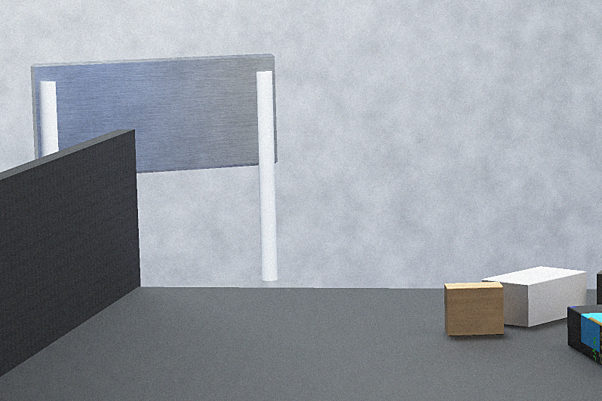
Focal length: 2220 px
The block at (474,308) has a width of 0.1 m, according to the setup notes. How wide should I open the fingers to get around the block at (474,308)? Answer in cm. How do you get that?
Physical size = 10.0 cm, as given
Answer: 10.0 cm
